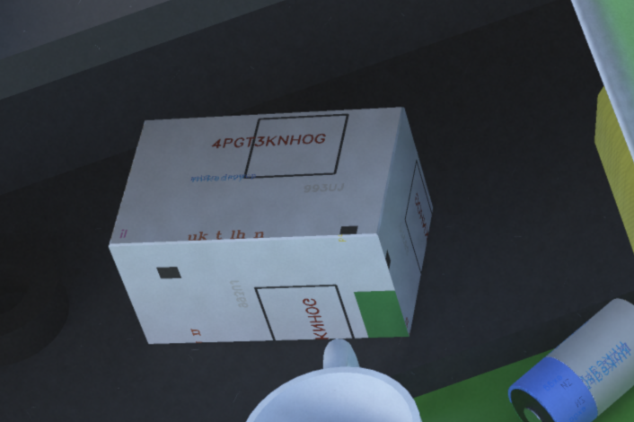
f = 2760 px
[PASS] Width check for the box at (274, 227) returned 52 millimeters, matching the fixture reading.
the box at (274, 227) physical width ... 52 millimeters
